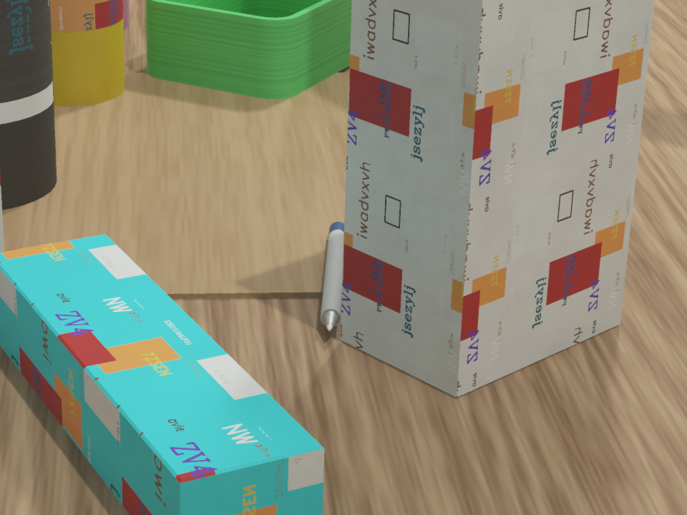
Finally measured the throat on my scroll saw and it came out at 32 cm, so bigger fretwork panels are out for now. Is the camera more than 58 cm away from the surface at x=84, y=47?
Yes.
